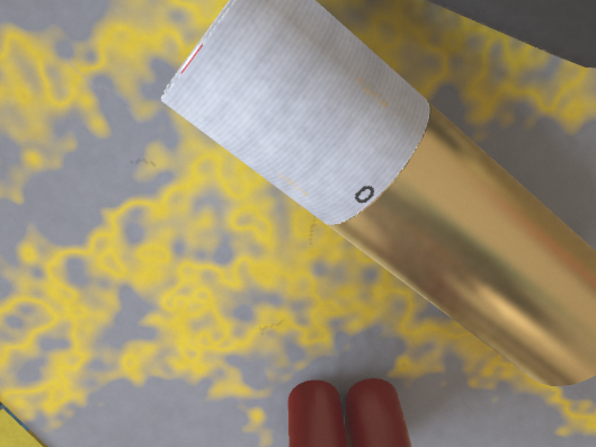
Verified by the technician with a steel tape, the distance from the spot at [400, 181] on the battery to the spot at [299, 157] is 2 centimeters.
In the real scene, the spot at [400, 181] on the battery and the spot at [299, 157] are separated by 2 centimeters, point to point.
